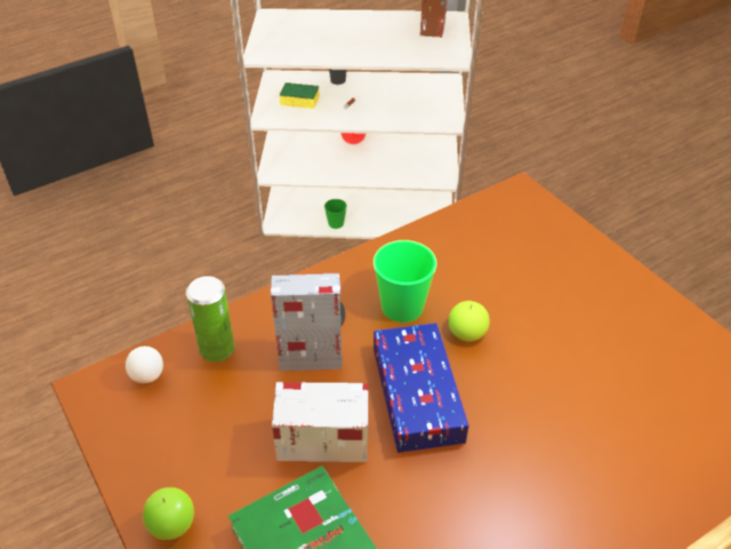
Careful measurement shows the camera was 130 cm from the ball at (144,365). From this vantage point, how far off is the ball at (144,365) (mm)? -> 1300
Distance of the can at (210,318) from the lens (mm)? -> 1288
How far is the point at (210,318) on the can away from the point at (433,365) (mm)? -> 372
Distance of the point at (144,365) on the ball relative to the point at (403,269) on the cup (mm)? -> 489
